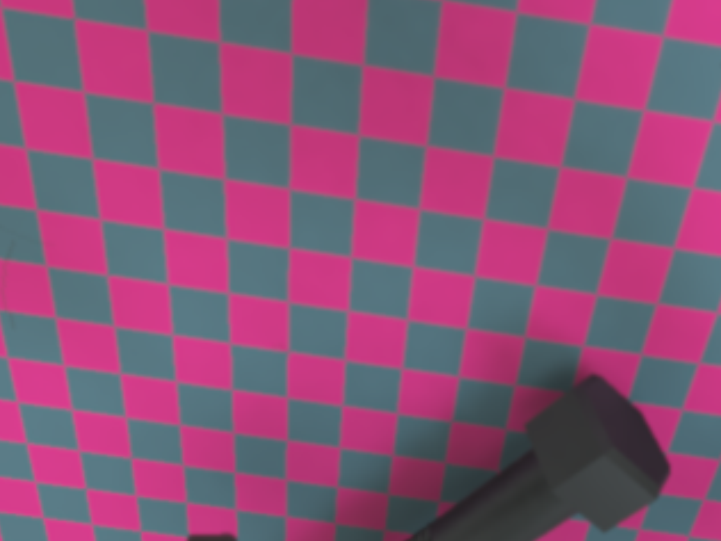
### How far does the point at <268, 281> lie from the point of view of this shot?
5.8 inches

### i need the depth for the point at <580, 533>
6.4 inches

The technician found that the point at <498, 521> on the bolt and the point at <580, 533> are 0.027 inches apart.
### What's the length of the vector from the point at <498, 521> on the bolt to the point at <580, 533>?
About 1.4 inches, going by the photo. Is 0.027 inches a typo?

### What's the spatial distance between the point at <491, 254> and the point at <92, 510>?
4.6 inches

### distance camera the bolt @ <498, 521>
5.5 inches

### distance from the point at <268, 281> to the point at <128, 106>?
1.5 inches

